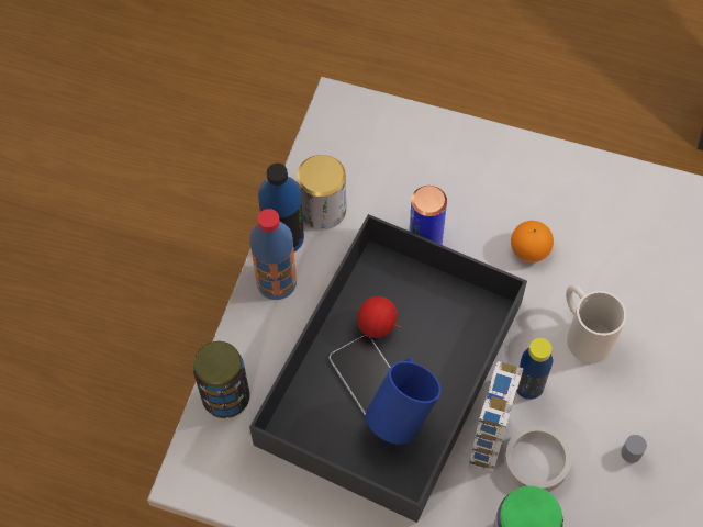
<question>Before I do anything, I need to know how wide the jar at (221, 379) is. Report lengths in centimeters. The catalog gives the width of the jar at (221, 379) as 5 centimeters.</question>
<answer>5 centimeters</answer>
